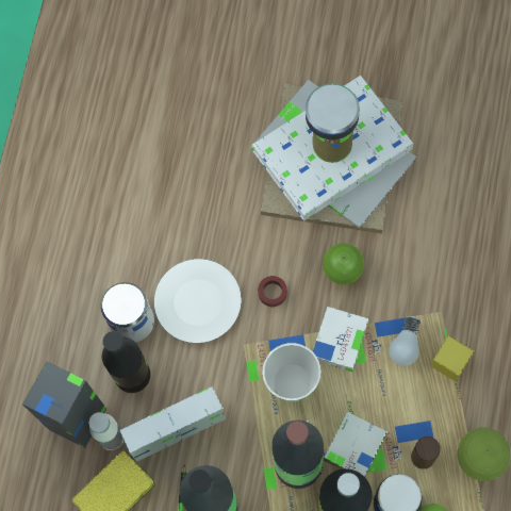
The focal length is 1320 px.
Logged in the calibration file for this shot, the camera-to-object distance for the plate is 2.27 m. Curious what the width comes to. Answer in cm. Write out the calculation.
Depth ≈ 227.0 cm (as stated)
Edge pixels: (154, 300), (240, 300)
Apparent size = 240 - 154 = 86 px
Actual size = depth × apparent size / focal length = 227.0 × 86 / 1320 = 14.8 cm
